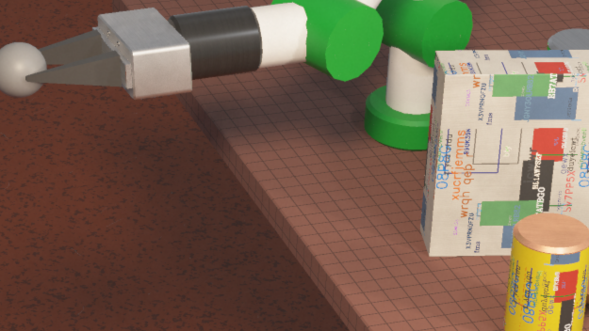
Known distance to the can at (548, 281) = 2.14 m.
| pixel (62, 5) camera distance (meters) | 4.07 |
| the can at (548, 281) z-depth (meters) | 2.14 |
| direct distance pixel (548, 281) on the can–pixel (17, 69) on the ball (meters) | 0.41 |
